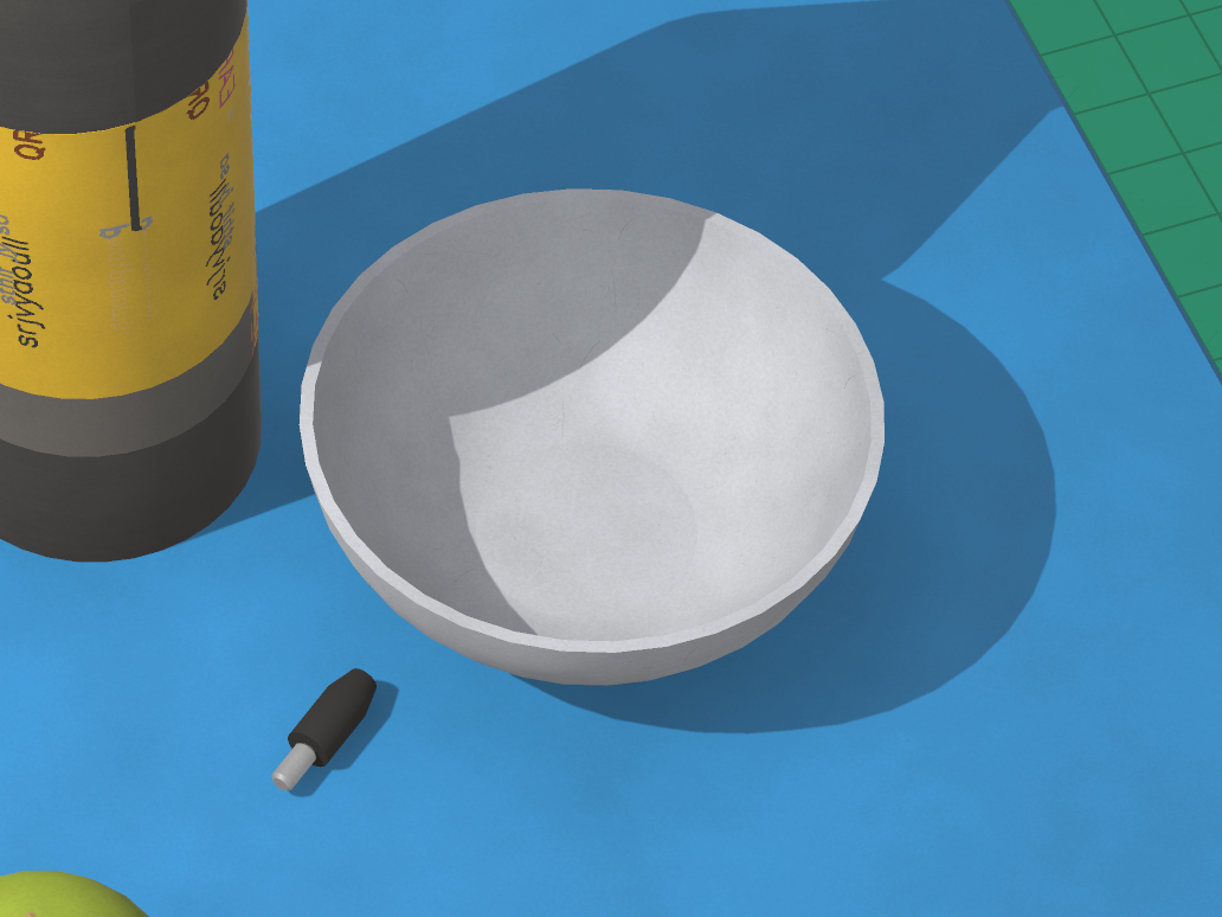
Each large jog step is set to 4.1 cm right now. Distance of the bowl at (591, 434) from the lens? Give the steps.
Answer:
Actual span ≈ 13.0 cm
Endpoints: (320, 503), (874, 365)
Span in pixels = sqrt((874 - 320)^2 + (503 - 365)^2) = 571 px
Focal length ≈ 5270 px
Distance from the camera = focal length * actual span / span in pixels = 5270 * 13.0 / 571 = 120.0 cm
